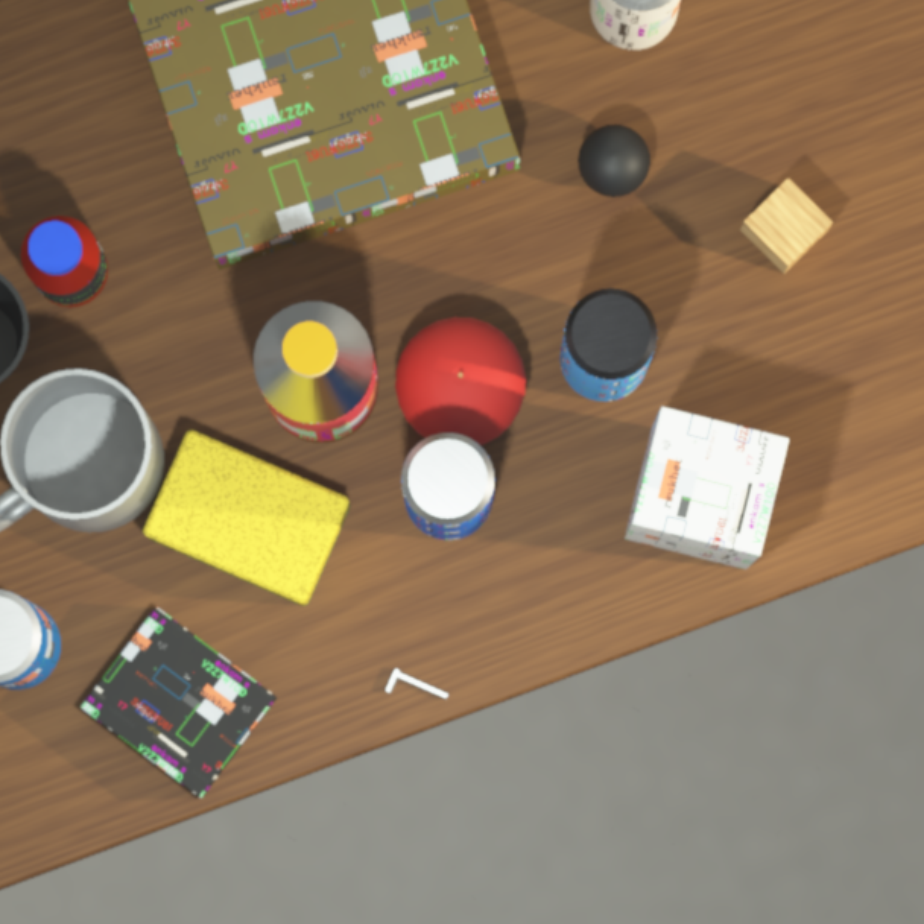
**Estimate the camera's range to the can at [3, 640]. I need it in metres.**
around 2.5 m

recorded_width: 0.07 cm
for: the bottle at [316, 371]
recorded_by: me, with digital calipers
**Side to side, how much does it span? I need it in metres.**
0.07 cm can't be right. It looks like about 0.07 m.

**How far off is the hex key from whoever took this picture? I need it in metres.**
around 2.63 m

